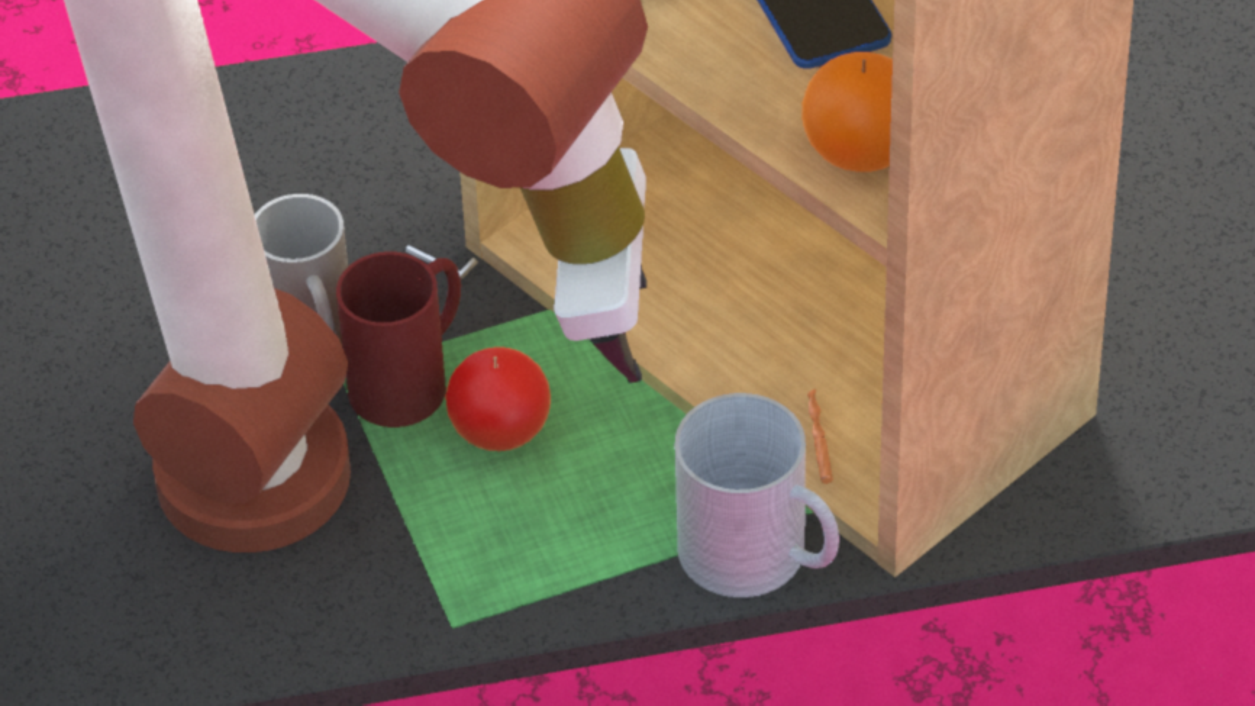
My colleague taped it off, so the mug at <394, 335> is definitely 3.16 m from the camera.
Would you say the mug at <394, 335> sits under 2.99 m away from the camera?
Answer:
no
